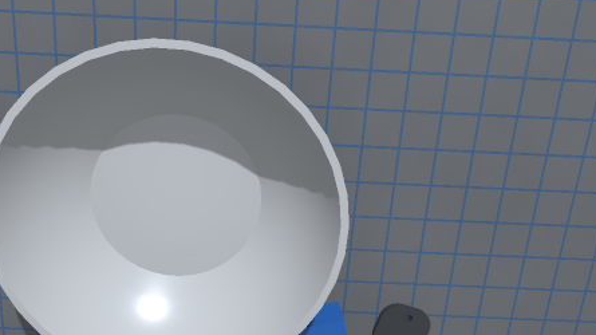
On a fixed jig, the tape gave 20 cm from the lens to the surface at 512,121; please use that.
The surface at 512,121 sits 20 cm from the camera.
